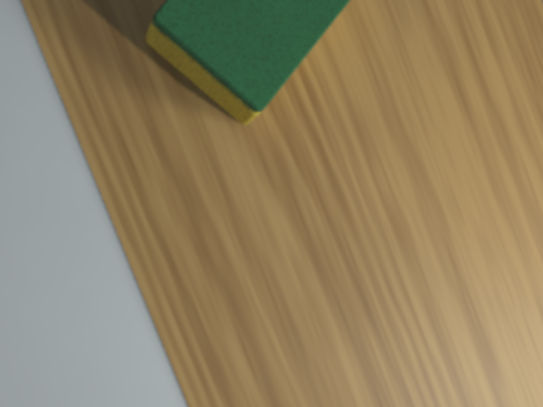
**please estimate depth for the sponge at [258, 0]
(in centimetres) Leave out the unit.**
34.9

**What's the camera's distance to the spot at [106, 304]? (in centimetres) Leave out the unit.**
34

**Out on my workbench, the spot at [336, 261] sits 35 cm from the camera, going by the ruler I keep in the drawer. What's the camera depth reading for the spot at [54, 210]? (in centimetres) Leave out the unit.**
31.7

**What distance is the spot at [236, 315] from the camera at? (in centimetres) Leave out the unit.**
33.2

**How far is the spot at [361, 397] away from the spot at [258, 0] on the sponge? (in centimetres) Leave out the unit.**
18.6

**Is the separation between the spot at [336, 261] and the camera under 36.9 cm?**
Yes.

